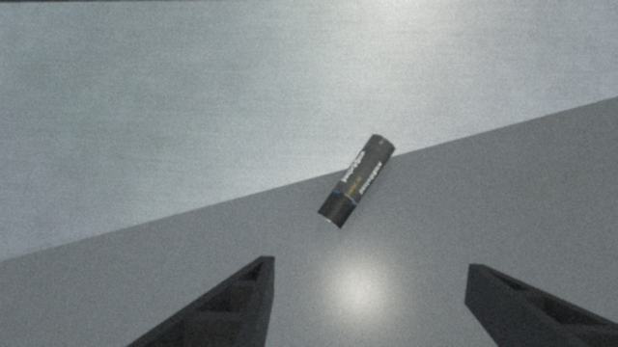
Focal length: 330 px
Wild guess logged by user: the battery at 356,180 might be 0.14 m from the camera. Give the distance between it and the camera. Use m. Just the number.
0.16
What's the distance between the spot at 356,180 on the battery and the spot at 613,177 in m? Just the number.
0.126
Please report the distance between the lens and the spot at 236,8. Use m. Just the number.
0.213
